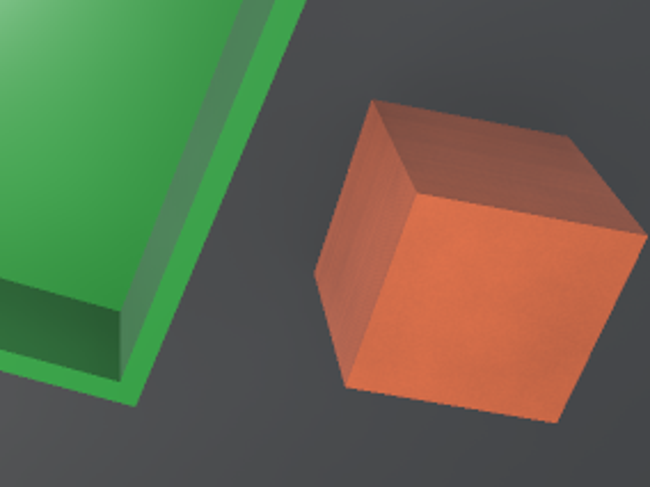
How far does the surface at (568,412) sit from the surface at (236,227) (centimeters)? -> Approx. 12.3 centimetres
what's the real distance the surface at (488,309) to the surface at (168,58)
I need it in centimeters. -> Approx. 10 centimetres
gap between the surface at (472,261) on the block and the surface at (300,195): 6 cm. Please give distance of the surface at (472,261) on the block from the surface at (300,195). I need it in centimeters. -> 6 centimetres
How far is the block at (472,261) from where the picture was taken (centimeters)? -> Approx. 26.3 centimetres
